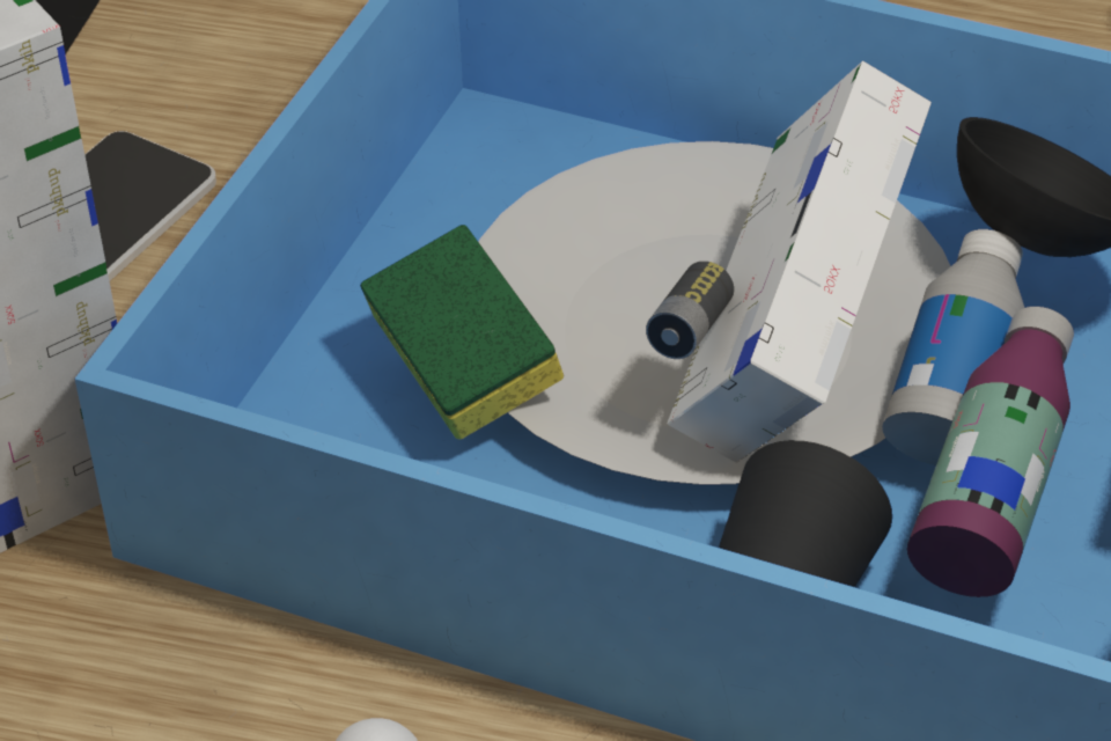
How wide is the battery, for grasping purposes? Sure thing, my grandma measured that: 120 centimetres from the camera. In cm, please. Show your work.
Depth ≈ 120.0 cm (given)
Endpoints: (668, 294), (711, 325)
Apparent size = √((711 − 668)² + (325 − 294)²) = 53 px
Focal length ≈ 2540 px
Physical size = depth × apparent size / focal length = 120.0 × 53 / 2540 = 2.5 cm
